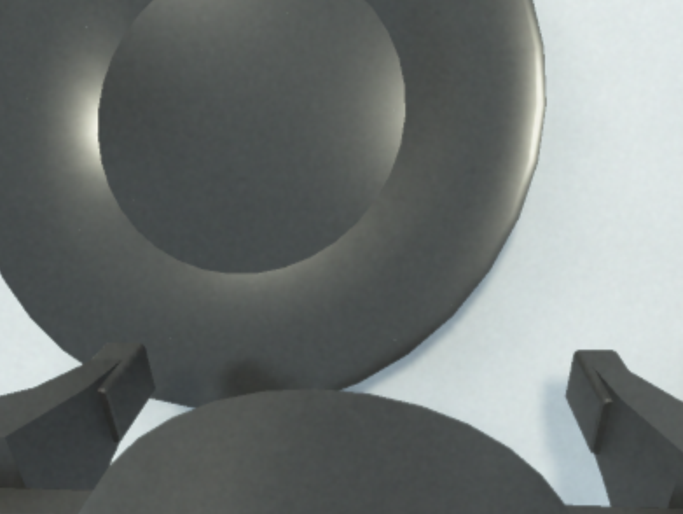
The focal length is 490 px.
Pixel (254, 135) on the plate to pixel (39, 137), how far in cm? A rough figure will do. Approx. 8 cm.
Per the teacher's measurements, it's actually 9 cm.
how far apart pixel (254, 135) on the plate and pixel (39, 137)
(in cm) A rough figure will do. 9 cm.
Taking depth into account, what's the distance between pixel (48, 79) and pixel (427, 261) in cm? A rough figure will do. Approx. 17 cm.
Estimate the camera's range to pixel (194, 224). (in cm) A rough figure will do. Approx. 20 cm.
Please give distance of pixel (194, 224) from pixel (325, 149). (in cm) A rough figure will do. Approx. 6 cm.
